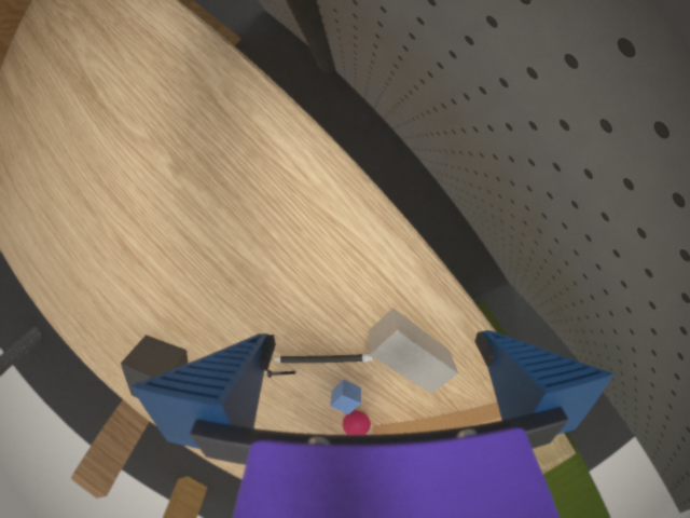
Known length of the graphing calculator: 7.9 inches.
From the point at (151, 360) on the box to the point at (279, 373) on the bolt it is 6.9 inches.
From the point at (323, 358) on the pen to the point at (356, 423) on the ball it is 4.2 inches.
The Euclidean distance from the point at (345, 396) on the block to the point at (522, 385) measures 11.6 inches.
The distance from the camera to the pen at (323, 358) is 13.1 inches.
